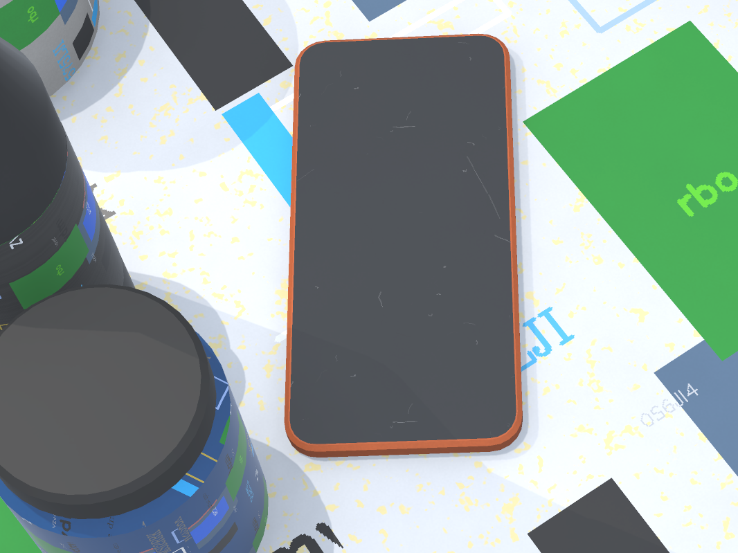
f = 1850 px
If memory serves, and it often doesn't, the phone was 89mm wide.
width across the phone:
76mm
